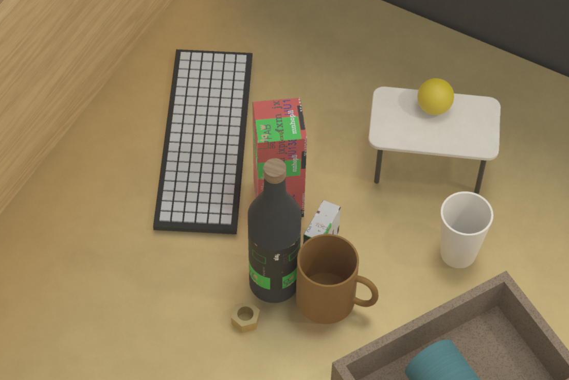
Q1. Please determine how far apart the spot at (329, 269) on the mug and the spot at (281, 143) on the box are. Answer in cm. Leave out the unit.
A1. 22

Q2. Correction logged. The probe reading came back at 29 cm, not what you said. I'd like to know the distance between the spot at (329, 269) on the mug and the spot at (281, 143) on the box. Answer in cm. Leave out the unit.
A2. 29

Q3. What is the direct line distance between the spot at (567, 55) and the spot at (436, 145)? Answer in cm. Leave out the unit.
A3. 45

